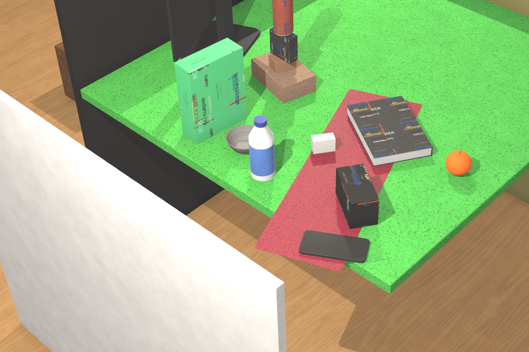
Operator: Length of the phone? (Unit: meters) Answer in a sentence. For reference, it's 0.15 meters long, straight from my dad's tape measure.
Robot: The span of the phone along its longest direction is 0.15 meters.
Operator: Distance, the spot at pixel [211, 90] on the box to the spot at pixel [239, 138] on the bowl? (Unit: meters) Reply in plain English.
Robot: Straight-line distance, the spot at pixel [211, 90] on the box to the spot at pixel [239, 138] on the bowl: 0.15 meters.
